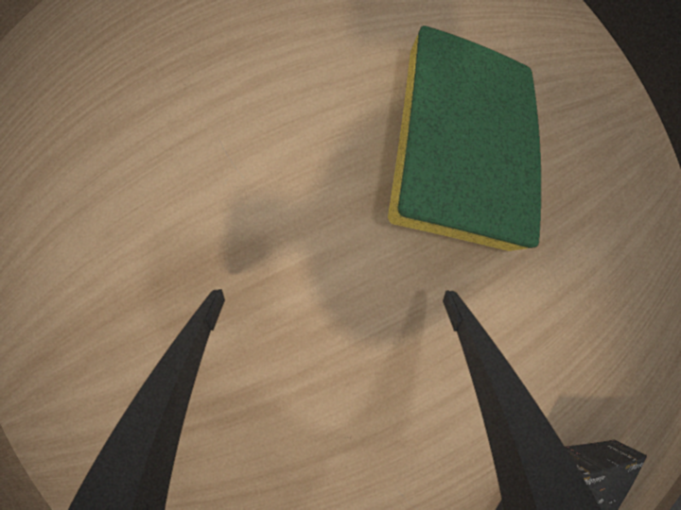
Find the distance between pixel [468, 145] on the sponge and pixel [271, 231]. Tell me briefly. 98mm
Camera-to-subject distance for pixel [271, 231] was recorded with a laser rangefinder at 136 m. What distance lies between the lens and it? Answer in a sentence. It looks closer to 136mm, so I'd double-check that 136 m.
